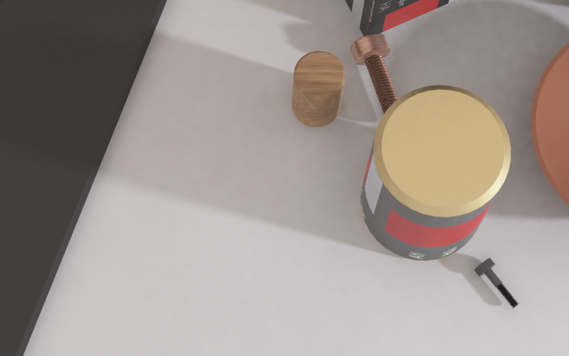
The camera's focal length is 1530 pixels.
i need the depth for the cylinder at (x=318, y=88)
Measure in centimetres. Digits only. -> 88.6
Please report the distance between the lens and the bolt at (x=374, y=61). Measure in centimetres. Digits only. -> 93.1
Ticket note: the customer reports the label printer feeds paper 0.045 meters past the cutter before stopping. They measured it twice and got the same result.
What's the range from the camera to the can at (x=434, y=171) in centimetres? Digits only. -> 81.4
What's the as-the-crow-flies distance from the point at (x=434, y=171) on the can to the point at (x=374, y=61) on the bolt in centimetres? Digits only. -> 13.7
